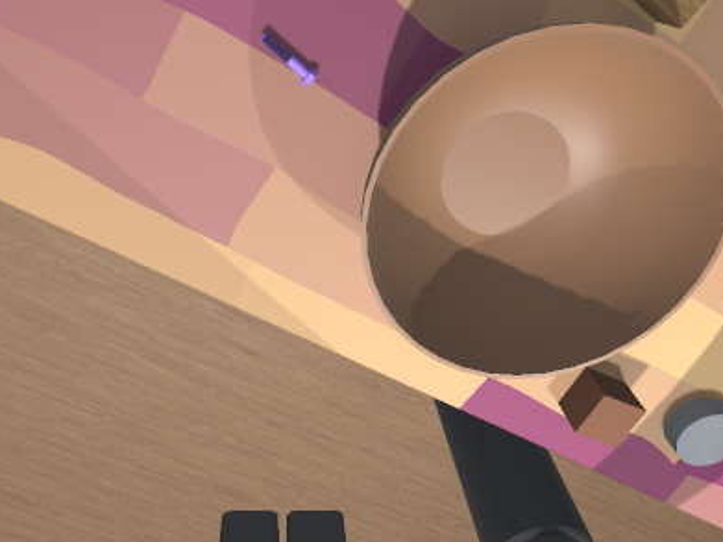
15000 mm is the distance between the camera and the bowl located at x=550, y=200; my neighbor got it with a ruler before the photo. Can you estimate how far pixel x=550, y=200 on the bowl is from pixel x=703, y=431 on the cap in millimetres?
224 mm
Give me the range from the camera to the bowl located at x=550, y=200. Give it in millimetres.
Roughly 465 mm. The 15000 mm figure must have the wrong number or unit.
